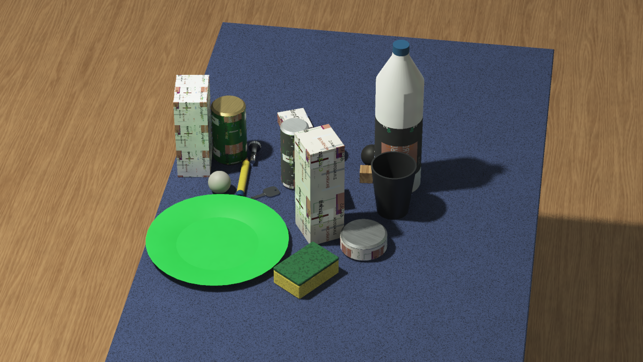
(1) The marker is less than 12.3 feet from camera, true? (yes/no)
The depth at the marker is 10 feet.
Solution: Yes
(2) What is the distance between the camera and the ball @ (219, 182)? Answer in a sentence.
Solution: That's 9.9 feet.
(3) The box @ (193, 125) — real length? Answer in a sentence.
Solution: It's 0.5 feet long.
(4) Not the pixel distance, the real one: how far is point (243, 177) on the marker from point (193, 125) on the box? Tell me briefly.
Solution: 0.4 feet
